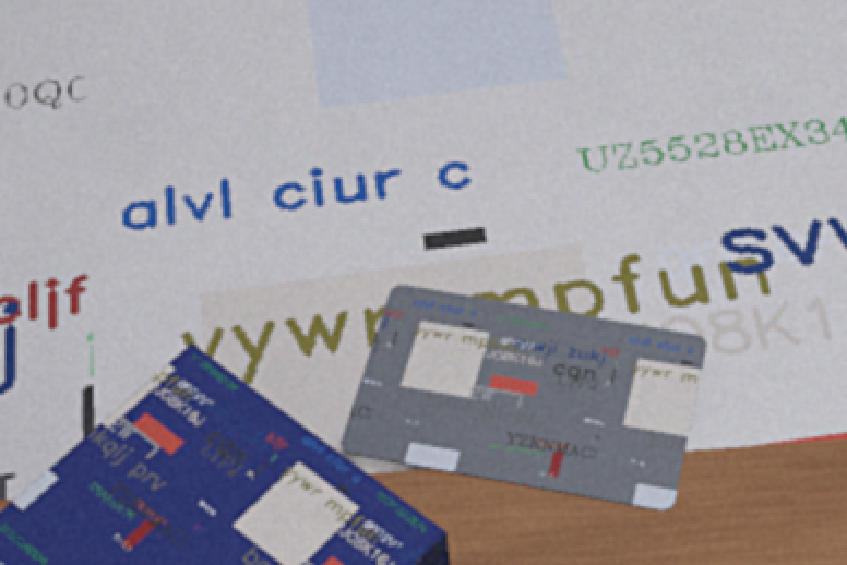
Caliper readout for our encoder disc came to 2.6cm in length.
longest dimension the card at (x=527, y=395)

About 8.5cm

